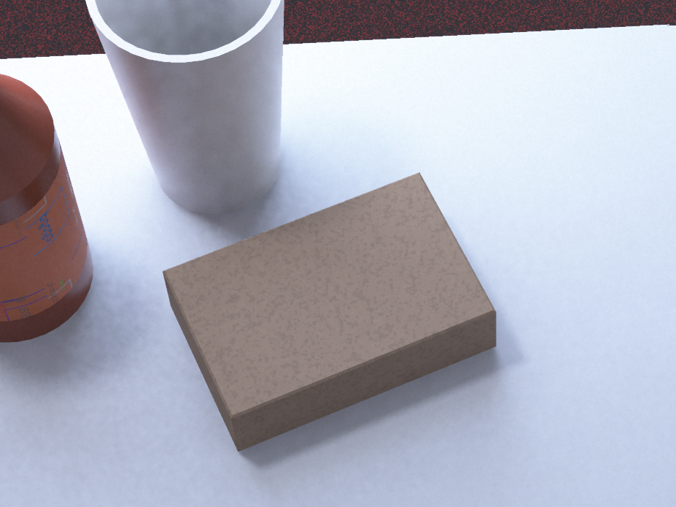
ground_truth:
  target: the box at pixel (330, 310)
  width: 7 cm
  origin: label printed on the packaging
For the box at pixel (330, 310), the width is 7 cm.
